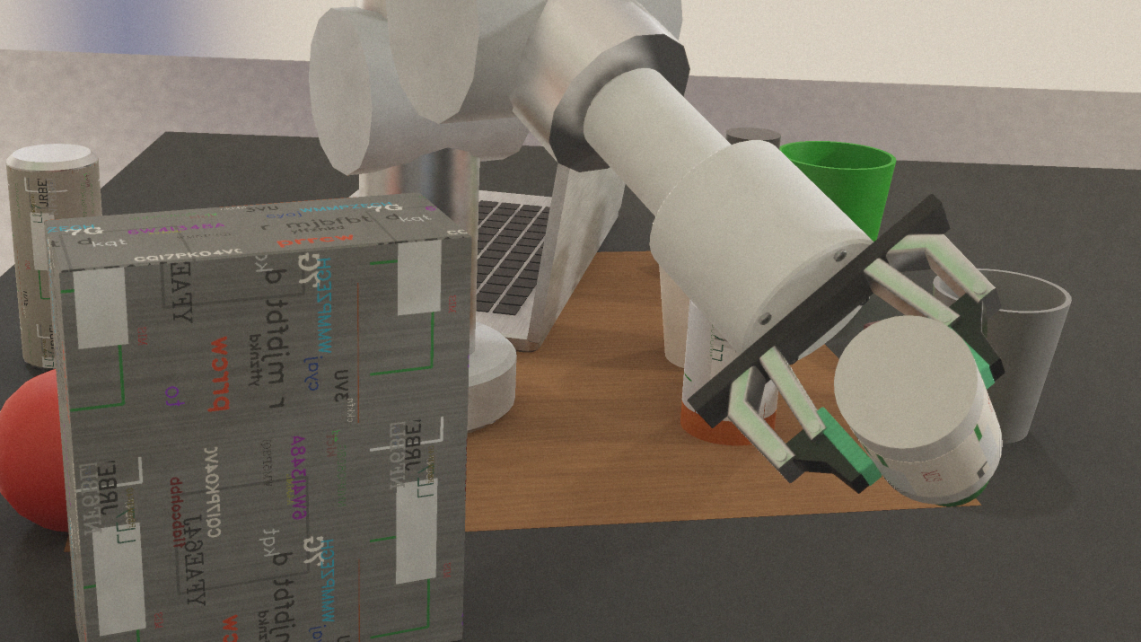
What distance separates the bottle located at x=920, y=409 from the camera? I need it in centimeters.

44 cm

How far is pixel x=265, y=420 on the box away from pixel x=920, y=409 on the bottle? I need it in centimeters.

25 cm

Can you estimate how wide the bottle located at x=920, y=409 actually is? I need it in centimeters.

4.2 cm

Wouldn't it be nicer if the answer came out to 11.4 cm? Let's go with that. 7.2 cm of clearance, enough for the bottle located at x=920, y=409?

Yes

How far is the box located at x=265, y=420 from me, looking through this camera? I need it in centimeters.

55.7 cm

